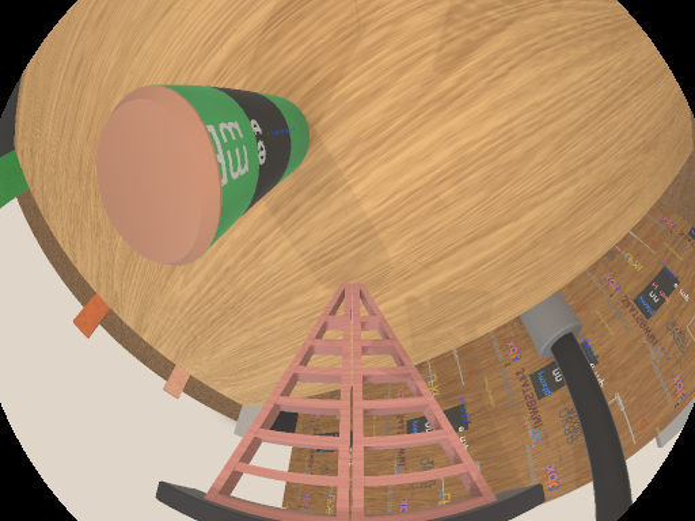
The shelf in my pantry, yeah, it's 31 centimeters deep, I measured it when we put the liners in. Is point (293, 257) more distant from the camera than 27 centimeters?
no
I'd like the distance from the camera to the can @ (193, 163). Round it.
Roughly 5 centimeters.
